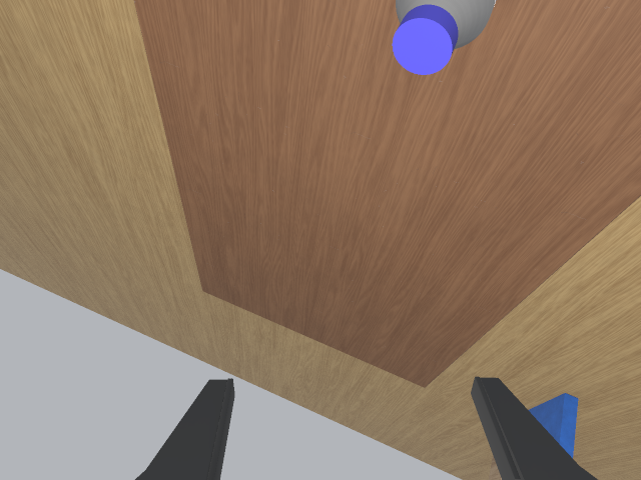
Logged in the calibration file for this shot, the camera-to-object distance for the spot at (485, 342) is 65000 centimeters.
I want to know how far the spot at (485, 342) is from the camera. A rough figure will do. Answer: That 65000 centimeters doesn't fit this picture. I'd estimate 219 centimeters.
